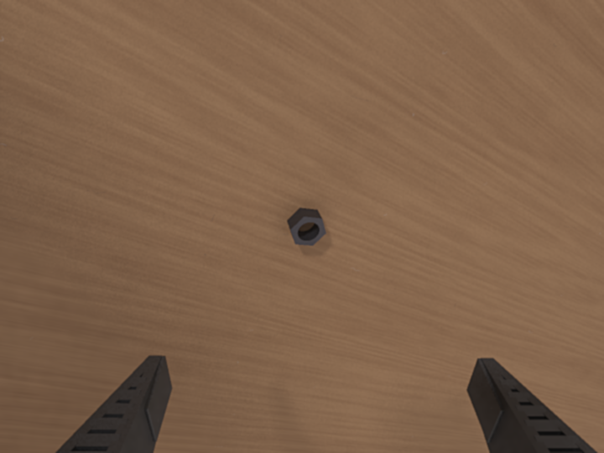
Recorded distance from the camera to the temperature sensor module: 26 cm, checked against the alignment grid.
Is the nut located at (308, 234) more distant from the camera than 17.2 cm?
yep

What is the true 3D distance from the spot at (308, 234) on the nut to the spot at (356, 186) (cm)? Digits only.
3.3

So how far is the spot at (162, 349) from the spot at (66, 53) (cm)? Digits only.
15.5

